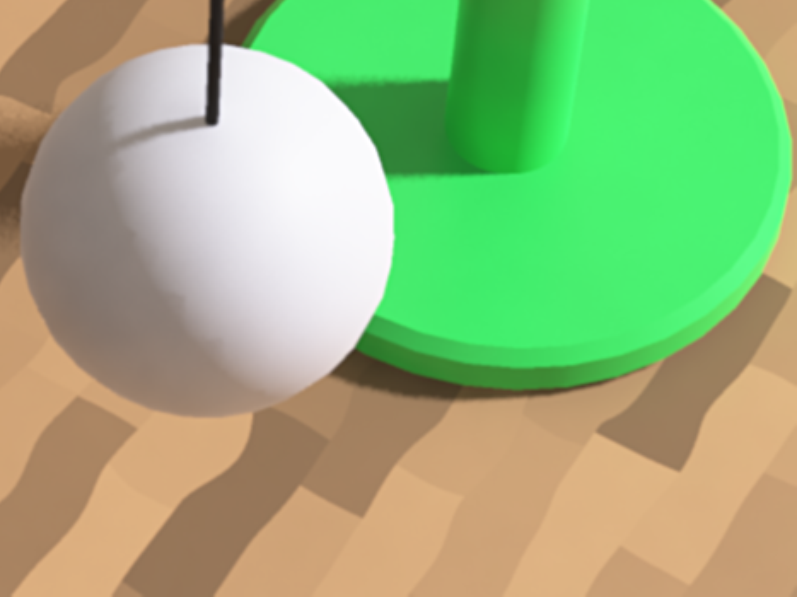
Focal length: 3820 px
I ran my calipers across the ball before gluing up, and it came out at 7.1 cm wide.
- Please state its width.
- 7.1 cm.
